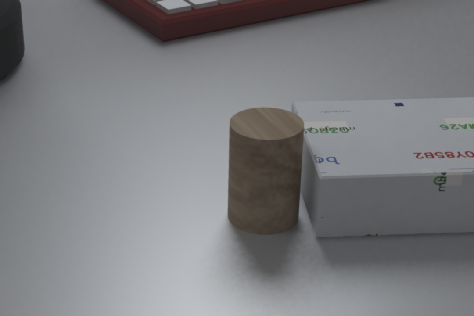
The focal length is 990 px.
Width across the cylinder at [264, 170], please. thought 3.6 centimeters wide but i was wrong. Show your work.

Distance from the camera ≈ 40.3 cm
Opposite edges: (229, 169), (301, 172)
Apparent size = √((301 − 229)² + (172 − 169)²) = 72 px
Actual size = distance from the camera × apparent size ÷ focal length = 40.3 × 72 ÷ 990 = 2.9 cm
